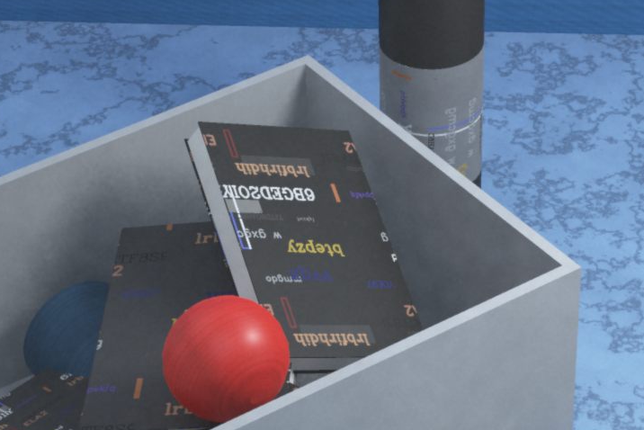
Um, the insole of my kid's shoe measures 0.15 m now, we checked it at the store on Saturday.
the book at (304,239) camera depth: 1.46 m.
